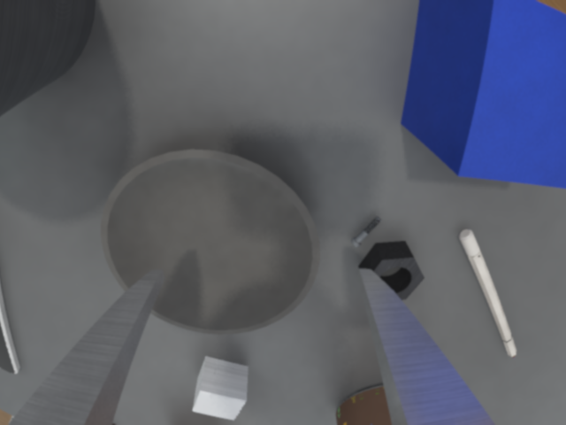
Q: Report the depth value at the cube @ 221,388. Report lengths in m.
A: ~0.182 meters
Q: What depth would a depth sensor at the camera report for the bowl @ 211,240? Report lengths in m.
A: ~0.153 meters
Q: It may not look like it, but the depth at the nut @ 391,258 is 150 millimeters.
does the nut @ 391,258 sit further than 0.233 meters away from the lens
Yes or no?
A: no
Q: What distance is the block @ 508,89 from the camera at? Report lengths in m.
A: ~0.076 meters
